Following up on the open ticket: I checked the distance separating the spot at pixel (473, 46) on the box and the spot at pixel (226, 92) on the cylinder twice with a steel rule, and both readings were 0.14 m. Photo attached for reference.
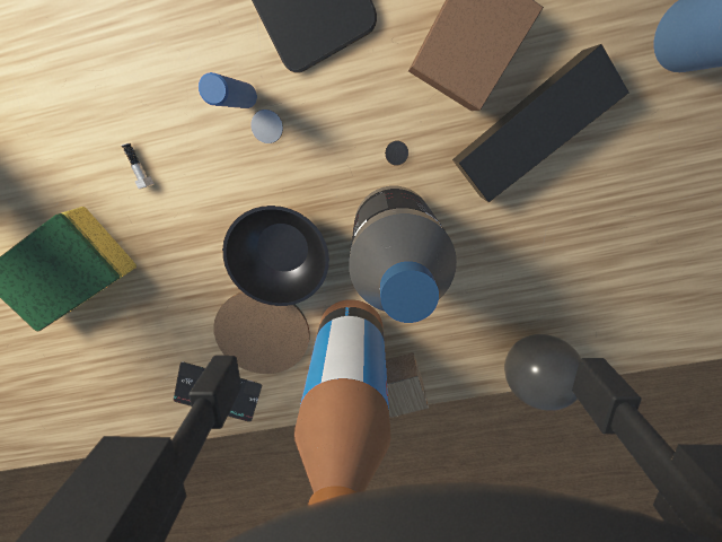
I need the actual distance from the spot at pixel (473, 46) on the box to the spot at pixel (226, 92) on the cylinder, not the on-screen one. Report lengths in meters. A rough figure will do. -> 0.14 m.
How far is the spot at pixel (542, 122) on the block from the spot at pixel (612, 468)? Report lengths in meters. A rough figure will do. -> Around 1.7 m.
